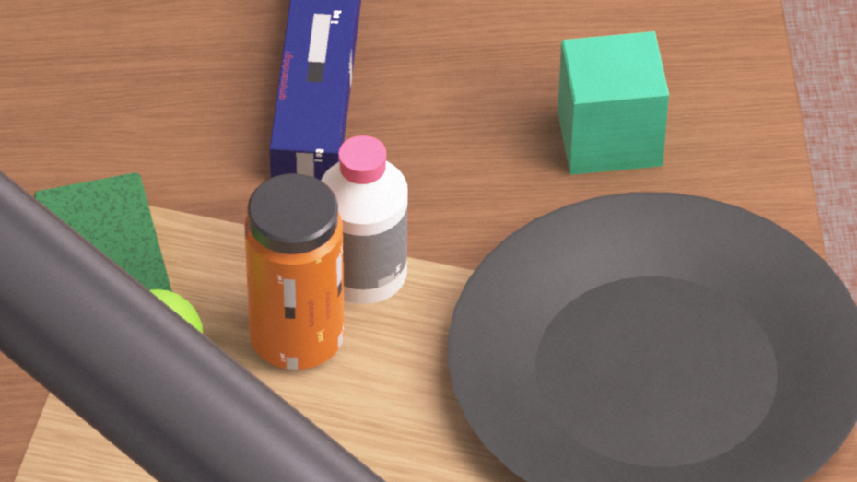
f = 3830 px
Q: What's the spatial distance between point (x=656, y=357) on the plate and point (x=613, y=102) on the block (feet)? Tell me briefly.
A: About 0.6 feet.
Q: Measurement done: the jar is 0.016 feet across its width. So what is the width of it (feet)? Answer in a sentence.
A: About 0.2 feet, going by the photo. Is 0.016 feet a typo?
